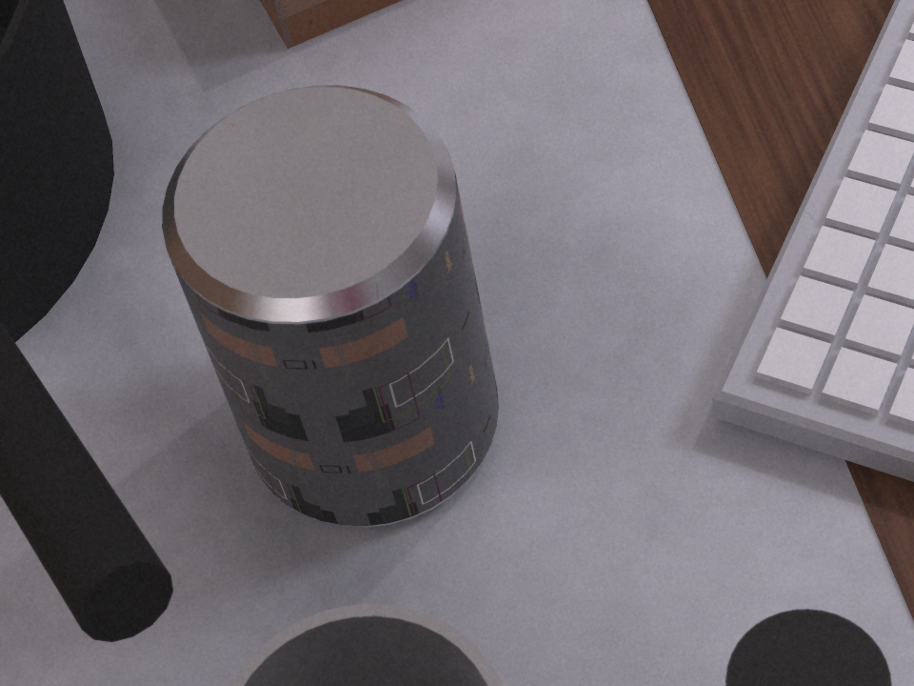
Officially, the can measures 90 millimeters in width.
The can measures 90 millimeters across.
